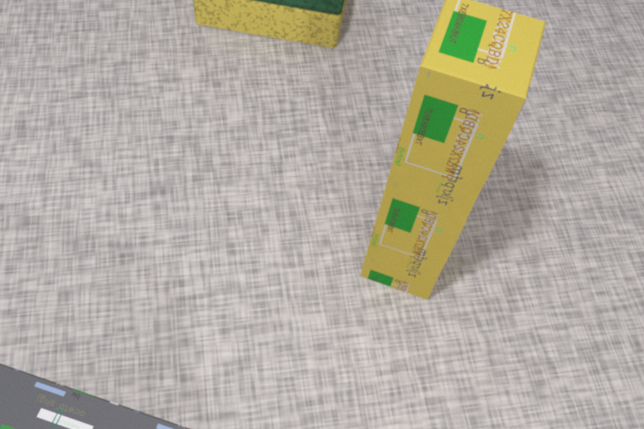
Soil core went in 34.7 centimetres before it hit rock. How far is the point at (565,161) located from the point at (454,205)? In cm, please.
Roughly 19.1 centimetres
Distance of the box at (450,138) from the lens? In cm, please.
Roughly 32.1 centimetres
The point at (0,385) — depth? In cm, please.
Roughly 33.2 centimetres
